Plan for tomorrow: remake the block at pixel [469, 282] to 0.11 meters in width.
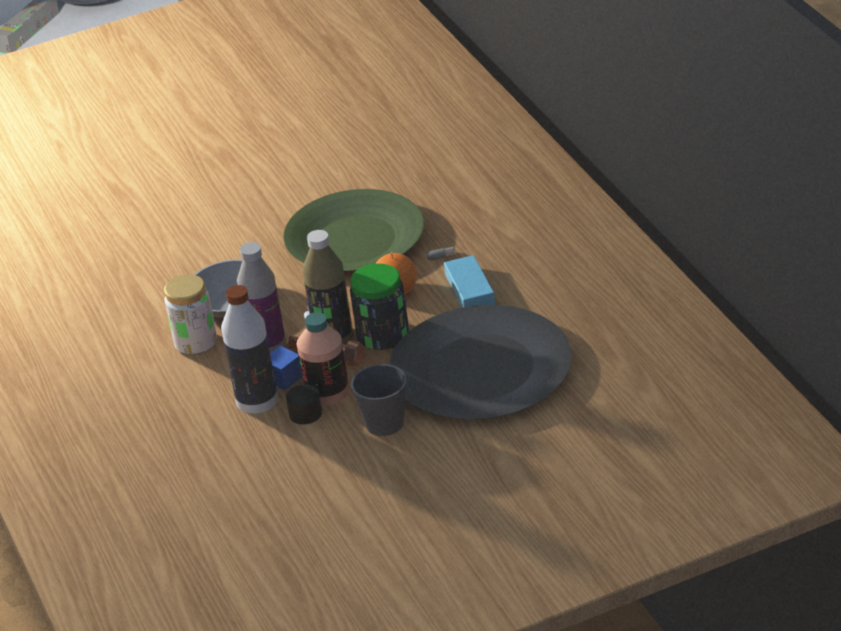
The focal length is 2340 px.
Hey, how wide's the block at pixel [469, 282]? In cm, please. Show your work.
Depth ≈ 348.7 cm
Endpoints: (453, 291), (484, 276)
Size in pixels = √((484 - 453)² + (291 - 276)²) = 34 px
Actual size = depth × size in pixels / focal length = 348.7 × 34 / 2340 = 5.1 cm
